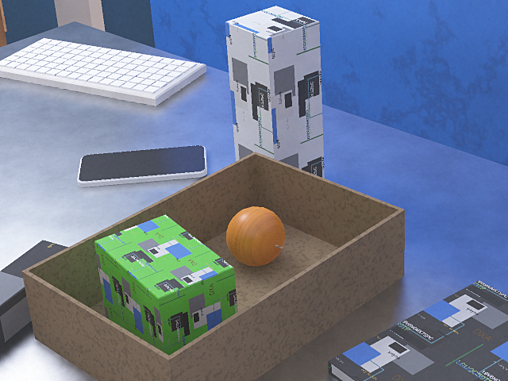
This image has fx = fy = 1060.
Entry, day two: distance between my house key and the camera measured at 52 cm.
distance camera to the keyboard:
153 cm
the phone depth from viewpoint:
127 cm
